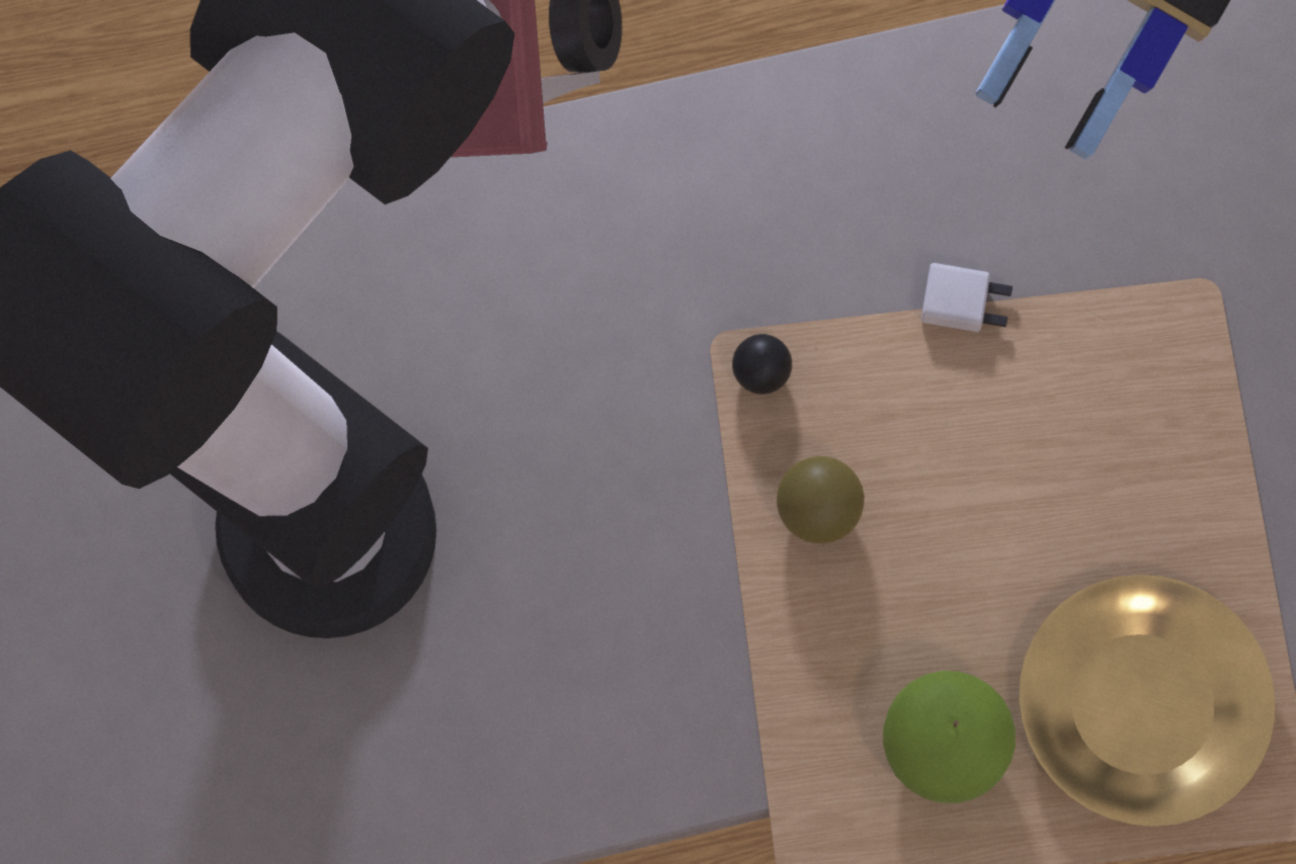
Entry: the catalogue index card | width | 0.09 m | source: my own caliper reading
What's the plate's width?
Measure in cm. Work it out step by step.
Depth ≈ 179.6 cm
Endpoints: (1056, 609), (1238, 791)
Span in the image = √((1238 − 1056)² + (791 − 609)²) = 257 px
Focal length ≈ 2830 px
Physical span = depth × span in the image ÷ focal length = 179.6 × 257 ÷ 2830 = 16.3 cm
